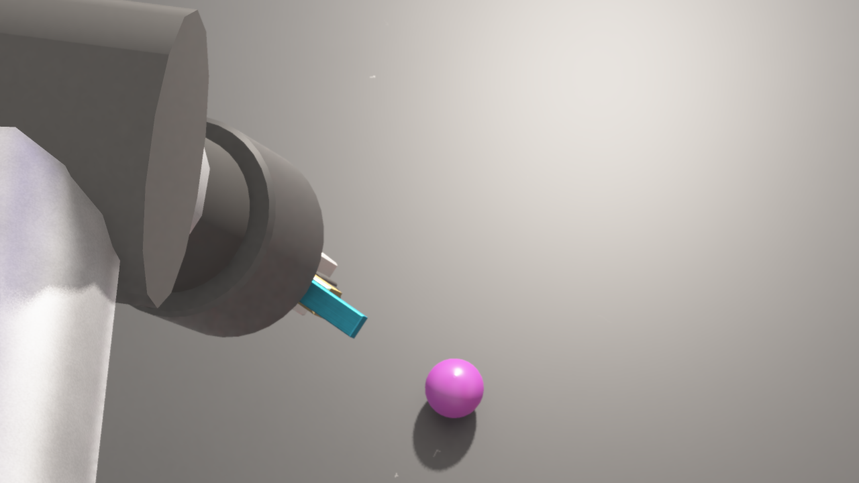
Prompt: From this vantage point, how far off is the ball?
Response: around 106.2 centimetres

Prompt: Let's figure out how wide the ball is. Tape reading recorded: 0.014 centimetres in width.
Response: 0.014 centimetres can't be right. It looks like about 2.8 centimetres.

